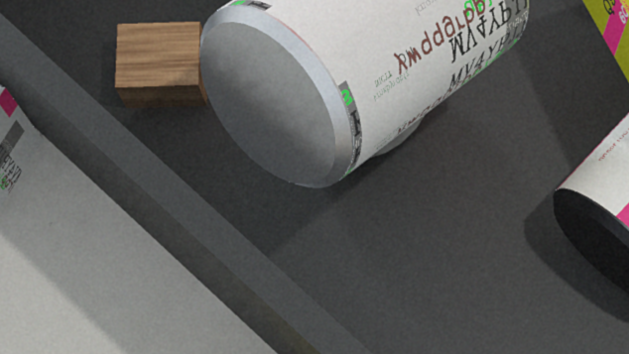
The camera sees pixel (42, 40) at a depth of 735 mm.
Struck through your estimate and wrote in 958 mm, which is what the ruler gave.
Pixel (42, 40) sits 958 mm from the camera.
